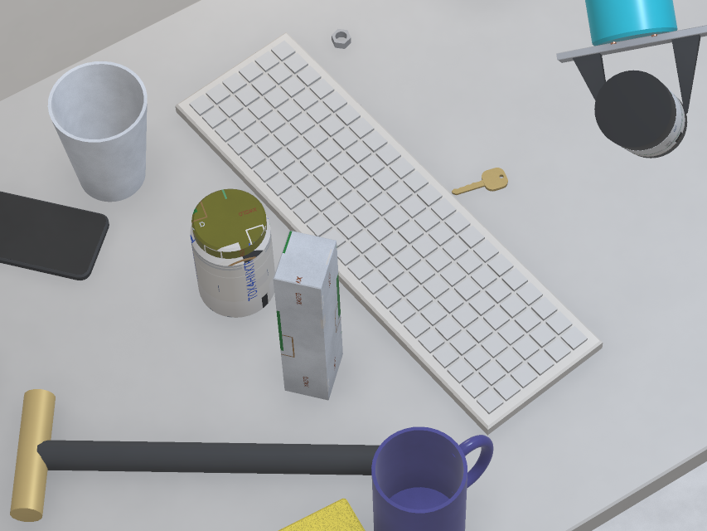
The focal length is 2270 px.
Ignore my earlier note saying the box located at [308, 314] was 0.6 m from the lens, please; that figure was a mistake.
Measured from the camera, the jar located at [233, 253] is 1.9 m away.
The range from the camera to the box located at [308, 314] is 1.8 m.
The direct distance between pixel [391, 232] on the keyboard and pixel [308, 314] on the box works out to 0.2 m.
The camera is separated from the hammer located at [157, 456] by 1.9 m.
